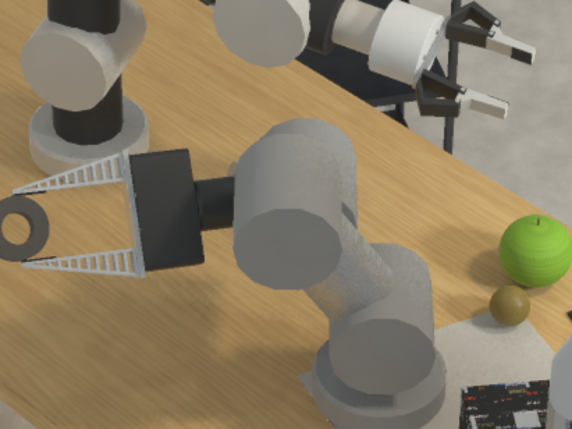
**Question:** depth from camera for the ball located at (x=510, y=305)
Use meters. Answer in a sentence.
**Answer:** It's roughly 2.73 metres from the lens.

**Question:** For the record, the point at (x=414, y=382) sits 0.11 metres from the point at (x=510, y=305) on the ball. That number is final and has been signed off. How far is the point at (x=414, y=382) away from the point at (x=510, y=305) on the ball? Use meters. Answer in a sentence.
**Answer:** It's 0.11 metres.

